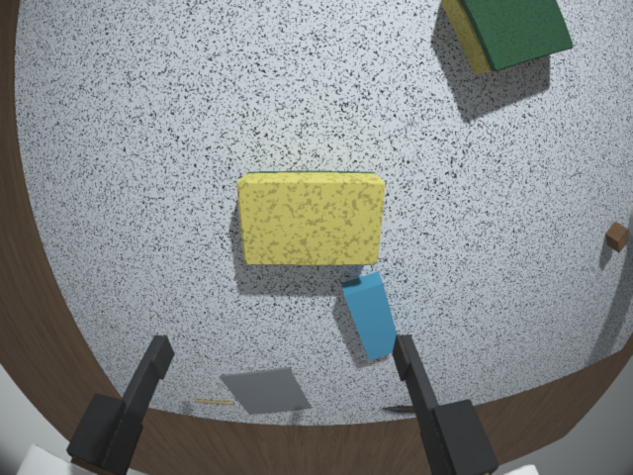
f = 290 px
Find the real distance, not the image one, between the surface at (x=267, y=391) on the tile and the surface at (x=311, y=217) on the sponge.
24.1cm
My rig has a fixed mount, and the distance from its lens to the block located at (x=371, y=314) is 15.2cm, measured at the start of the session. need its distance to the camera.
15.2cm
